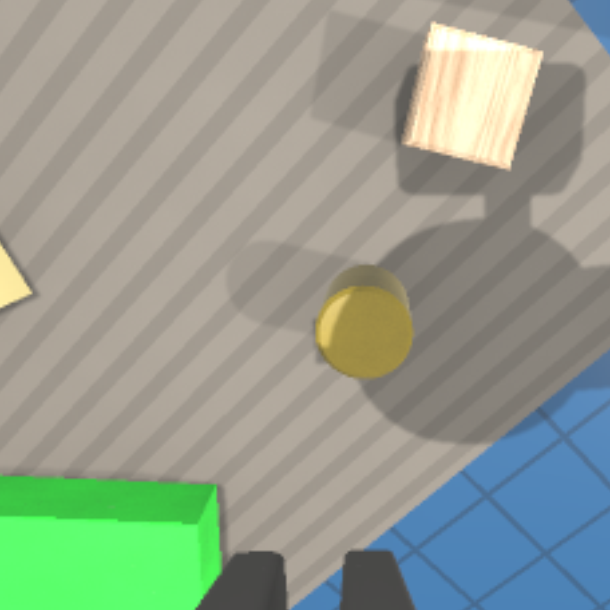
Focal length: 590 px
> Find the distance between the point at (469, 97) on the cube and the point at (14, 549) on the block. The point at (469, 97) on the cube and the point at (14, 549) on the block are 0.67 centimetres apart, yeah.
I think there's been a mix-up: it looks like 22.7 centimetres, not 0.67 centimetres.
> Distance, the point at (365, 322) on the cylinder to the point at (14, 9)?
14.9 centimetres
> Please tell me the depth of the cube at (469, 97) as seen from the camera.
16.9 centimetres
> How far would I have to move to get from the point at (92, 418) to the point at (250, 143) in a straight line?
12.6 centimetres
